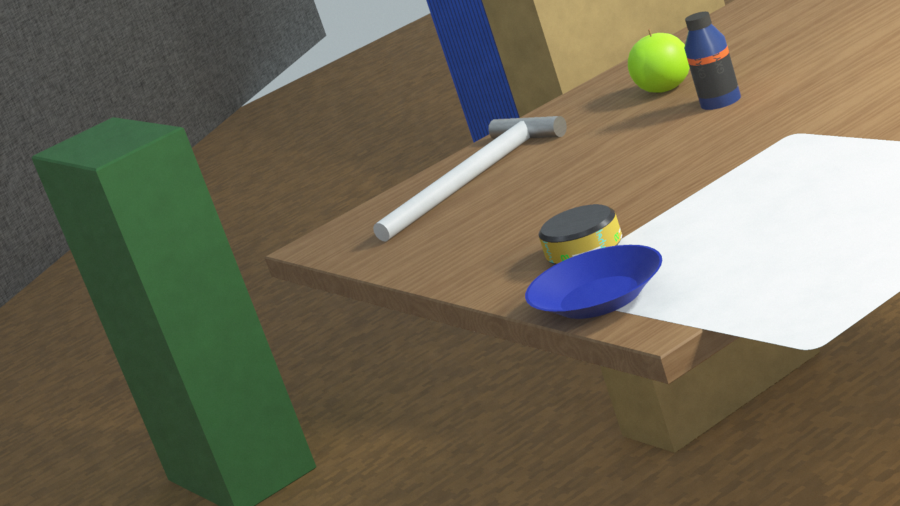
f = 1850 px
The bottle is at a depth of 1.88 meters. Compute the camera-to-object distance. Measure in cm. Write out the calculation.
Depth = 188.0 cm (from the question)
No estimate is needed, so the answer is 188.0 cm.
